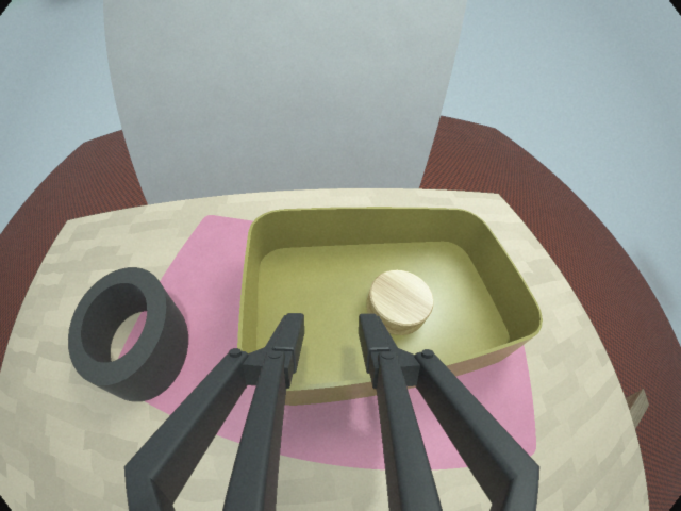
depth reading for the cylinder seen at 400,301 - 8.7 inches
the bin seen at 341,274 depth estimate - 10.4 inches
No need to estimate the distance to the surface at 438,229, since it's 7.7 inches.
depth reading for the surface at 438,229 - 7.7 inches
